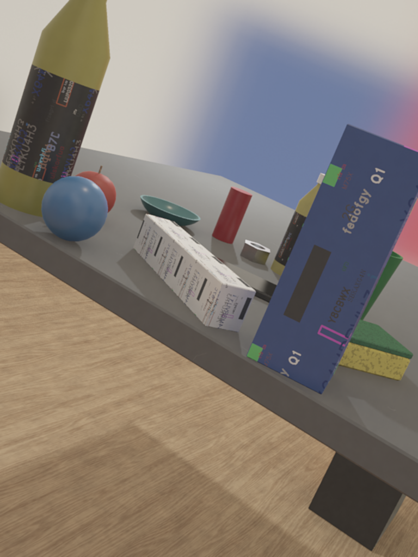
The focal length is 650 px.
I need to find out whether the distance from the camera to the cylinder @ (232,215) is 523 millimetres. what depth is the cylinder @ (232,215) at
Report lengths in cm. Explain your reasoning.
True size ≈ 3.4 cm
Opposite edges: (221, 211), (242, 219)
Apparent size = sqrt((242 - 221)^2 + (219 - 211)^2) = 22 px
Distance = focal length * true size / apparent size = 650 * 3.4 / 22 = 100.5 cm
